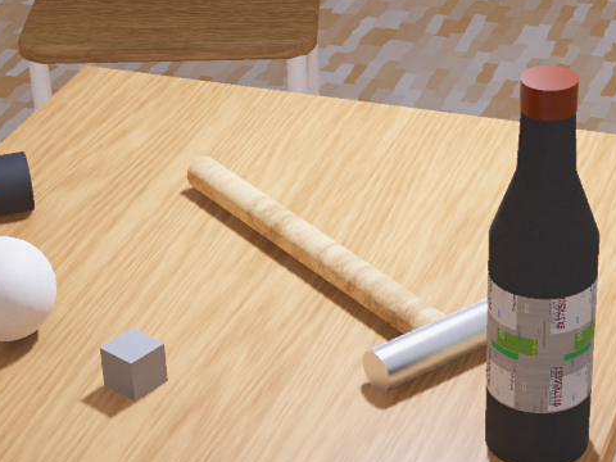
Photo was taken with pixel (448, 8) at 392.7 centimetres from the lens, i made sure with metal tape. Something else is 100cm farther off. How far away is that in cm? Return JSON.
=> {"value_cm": 492.7}
